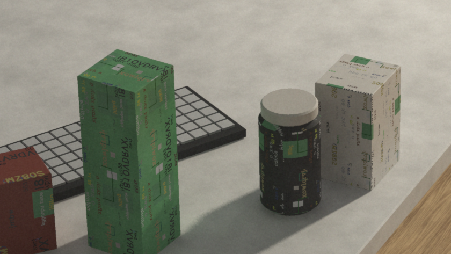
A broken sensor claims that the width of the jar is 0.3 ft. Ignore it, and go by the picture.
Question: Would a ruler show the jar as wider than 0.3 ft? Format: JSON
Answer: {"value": false}

